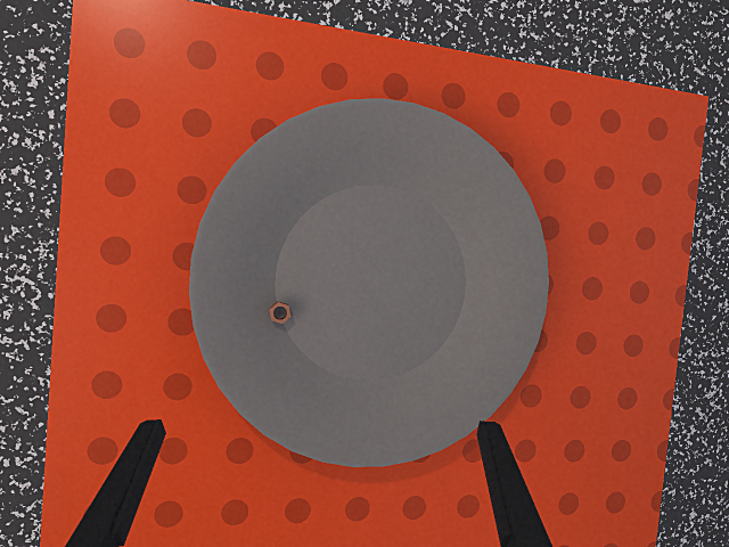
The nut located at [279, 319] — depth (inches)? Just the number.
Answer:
10
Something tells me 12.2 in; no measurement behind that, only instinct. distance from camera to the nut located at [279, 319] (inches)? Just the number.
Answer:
10
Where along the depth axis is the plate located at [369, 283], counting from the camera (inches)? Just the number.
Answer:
10.6
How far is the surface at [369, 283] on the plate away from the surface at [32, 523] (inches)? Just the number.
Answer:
7.9
